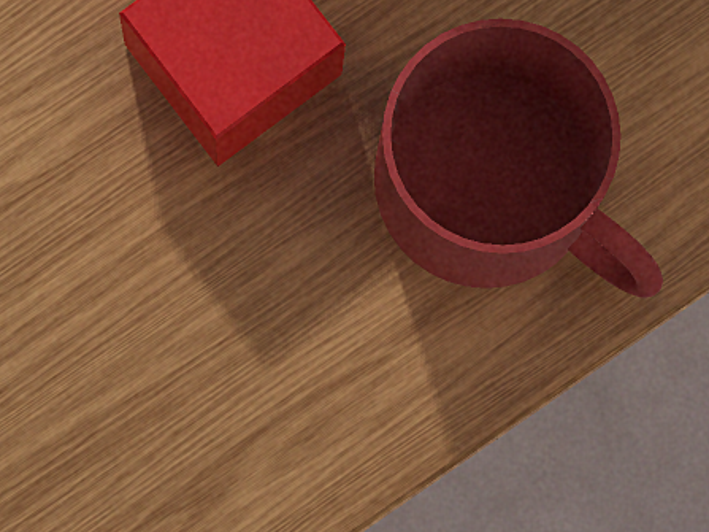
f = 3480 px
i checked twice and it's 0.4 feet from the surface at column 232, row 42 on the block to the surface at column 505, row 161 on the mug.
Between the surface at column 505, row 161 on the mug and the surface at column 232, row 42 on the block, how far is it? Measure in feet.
0.4
